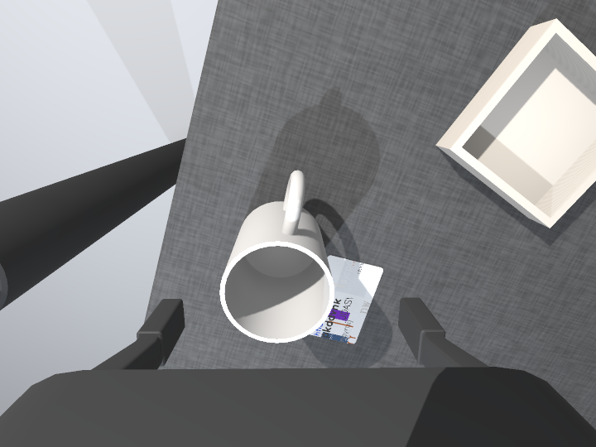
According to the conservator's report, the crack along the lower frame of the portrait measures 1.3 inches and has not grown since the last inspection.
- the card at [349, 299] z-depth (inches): 13.3
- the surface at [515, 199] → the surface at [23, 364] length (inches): 64.1
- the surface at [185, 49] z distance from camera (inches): 38.6
